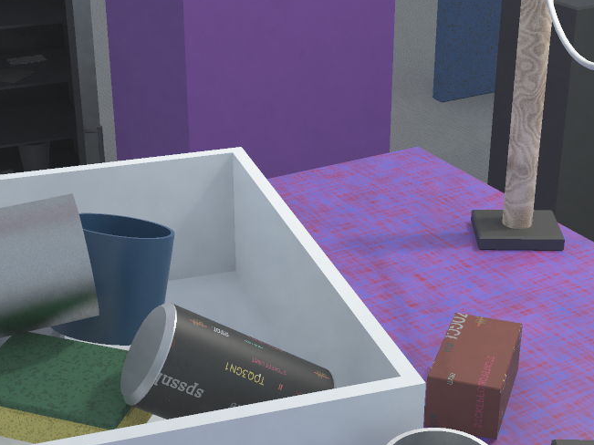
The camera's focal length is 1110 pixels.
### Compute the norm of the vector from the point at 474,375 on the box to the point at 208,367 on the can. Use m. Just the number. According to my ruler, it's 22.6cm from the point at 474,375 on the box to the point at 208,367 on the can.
0.226

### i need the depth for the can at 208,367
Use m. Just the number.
0.652

